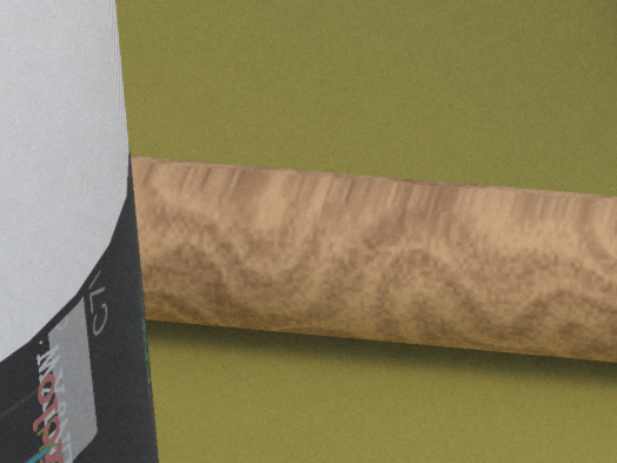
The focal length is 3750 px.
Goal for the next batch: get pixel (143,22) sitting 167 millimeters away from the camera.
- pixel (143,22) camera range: 657 millimeters.
